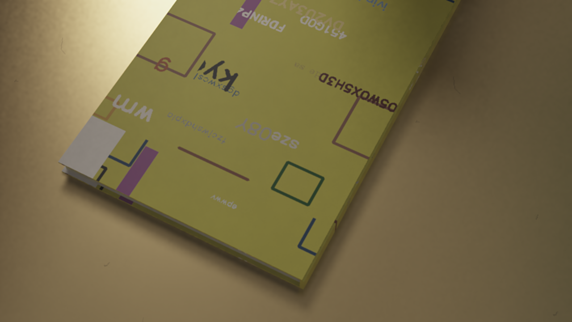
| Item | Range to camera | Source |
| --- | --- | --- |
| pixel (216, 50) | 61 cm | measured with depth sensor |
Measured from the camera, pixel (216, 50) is 61 cm away.
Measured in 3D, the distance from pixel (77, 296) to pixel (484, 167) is 25.3 cm.
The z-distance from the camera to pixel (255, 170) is 56.7 cm.
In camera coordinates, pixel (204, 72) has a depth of 60.2 cm.
